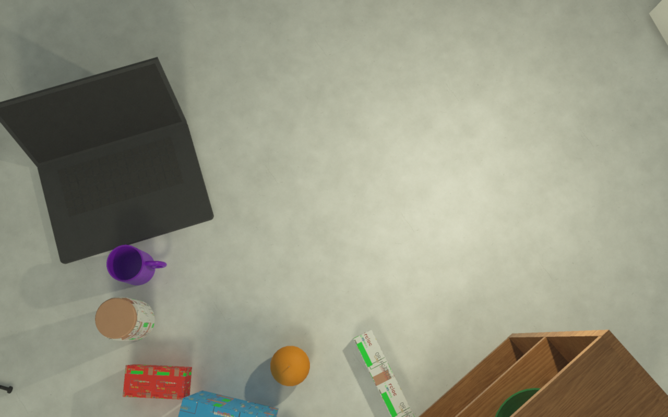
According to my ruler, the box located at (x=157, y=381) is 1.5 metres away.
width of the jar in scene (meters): 0.08
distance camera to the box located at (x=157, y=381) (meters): 1.5
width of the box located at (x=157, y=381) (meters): 0.07
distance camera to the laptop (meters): 1.64
